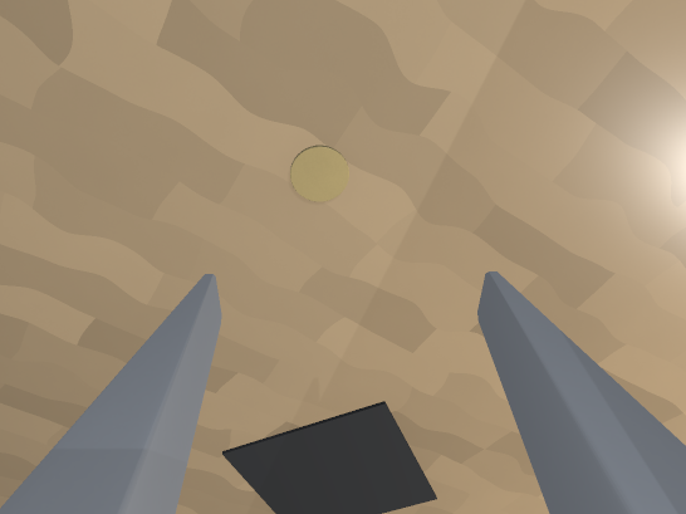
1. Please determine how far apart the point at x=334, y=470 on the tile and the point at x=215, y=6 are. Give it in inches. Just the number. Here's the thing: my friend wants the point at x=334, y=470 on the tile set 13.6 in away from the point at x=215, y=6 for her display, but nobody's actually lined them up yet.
10.8
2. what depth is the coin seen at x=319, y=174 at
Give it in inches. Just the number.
8
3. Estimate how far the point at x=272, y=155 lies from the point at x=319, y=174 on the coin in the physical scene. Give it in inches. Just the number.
0.8
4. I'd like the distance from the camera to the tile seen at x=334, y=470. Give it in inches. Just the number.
12.5
